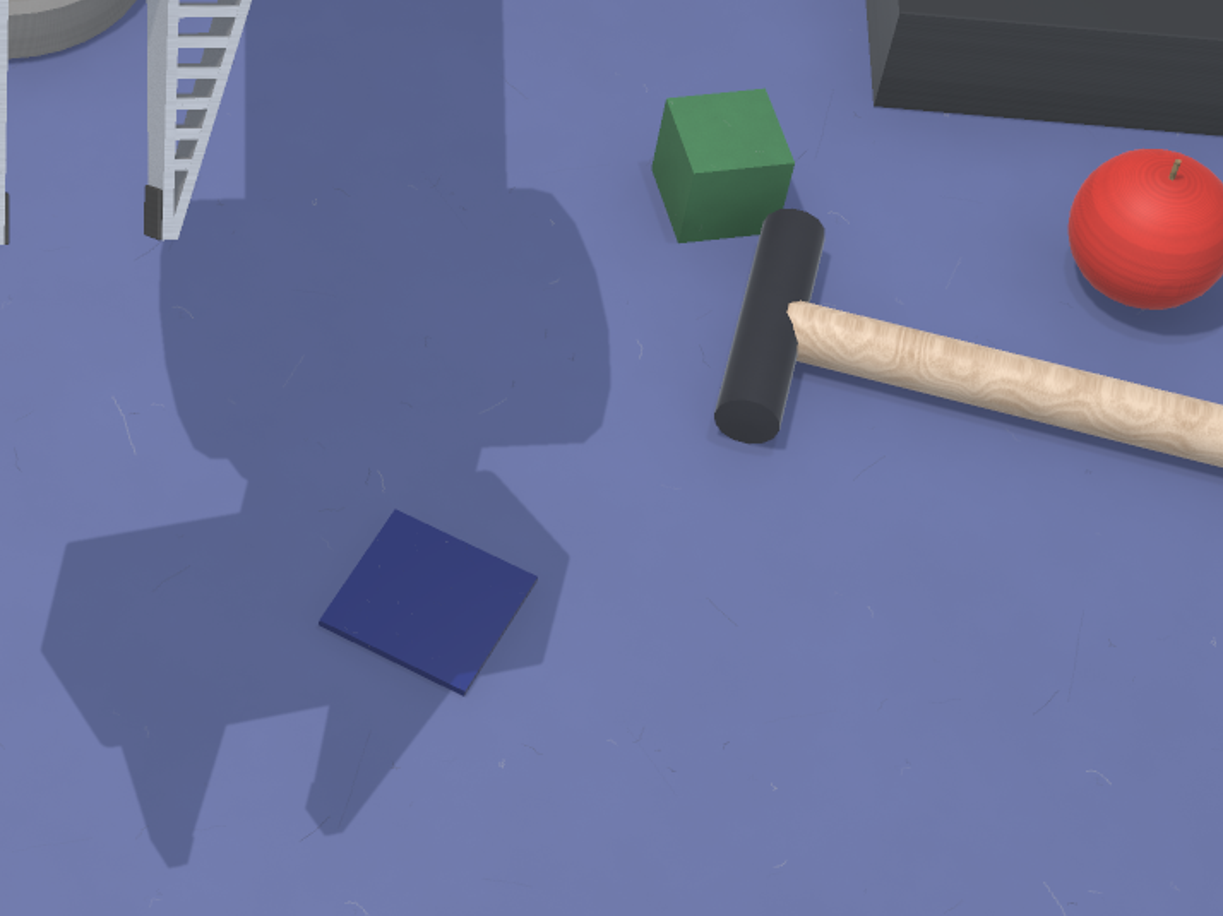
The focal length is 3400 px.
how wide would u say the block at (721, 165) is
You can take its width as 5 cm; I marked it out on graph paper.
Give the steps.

Actual size ≈ 5.0 cm, as given
No estimate is needed, so the answer is 5.0 cm.
